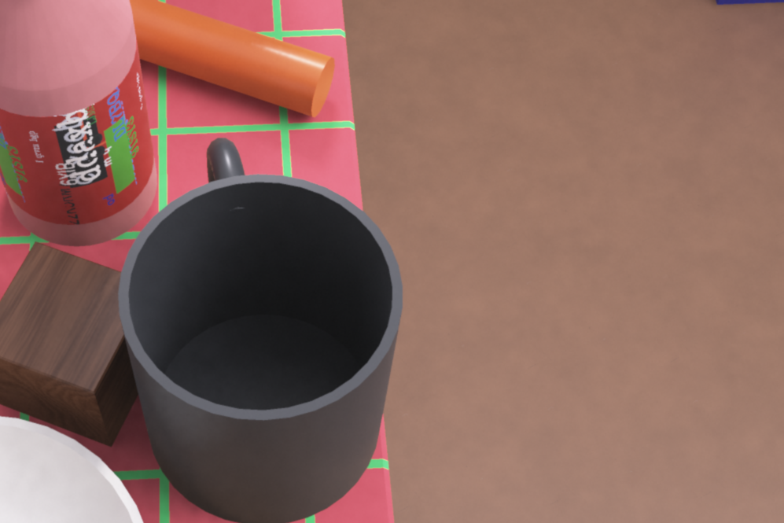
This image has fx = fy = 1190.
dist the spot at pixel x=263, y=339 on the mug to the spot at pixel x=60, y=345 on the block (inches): 3.1
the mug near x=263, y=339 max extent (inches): 4.6
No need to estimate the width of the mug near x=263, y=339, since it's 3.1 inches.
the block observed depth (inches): 15
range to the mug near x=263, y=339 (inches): 16.8
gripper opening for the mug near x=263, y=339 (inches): 3.1
